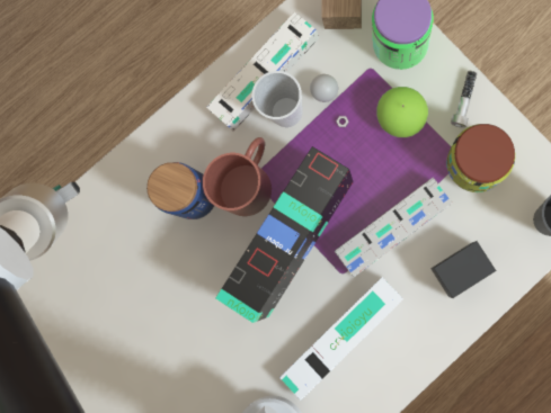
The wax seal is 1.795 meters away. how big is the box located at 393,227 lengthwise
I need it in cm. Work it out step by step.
Depth ~ 108.5 cm
Opposite edges: (344, 263), (442, 190)
Size in pixels = sqrt((442 - 344)**2 + (263 - 190)**2) = 122 px
Focal length ~ 760 px
True size = depth * size in pixels / focal length = 108.5 * 122 / 760 = 17.4 cm
